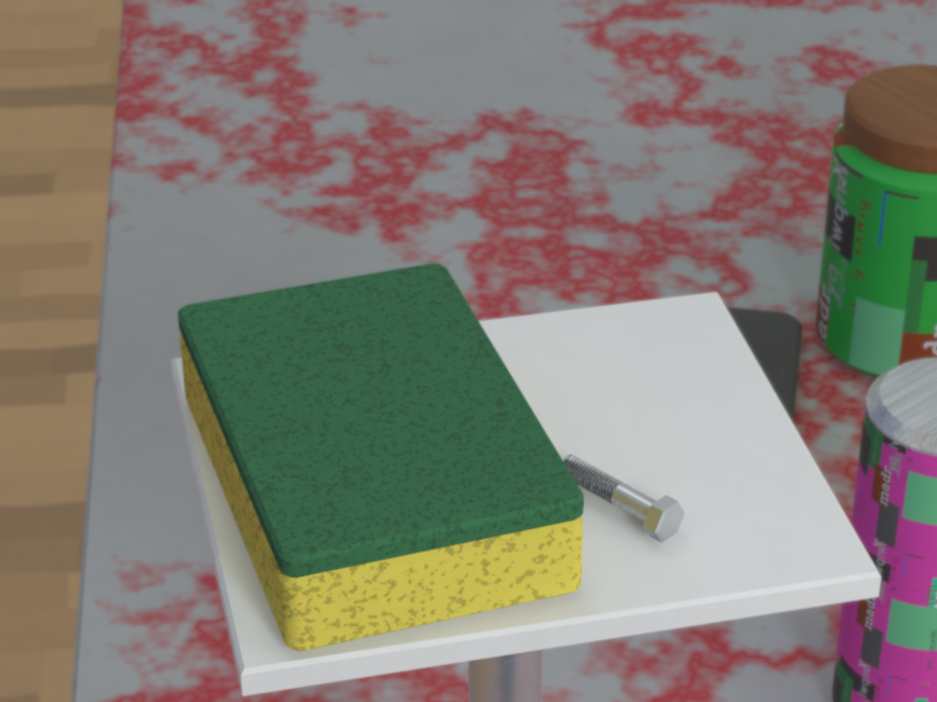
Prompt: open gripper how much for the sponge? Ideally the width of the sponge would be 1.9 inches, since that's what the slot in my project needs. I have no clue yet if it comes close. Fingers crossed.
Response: 3 inches

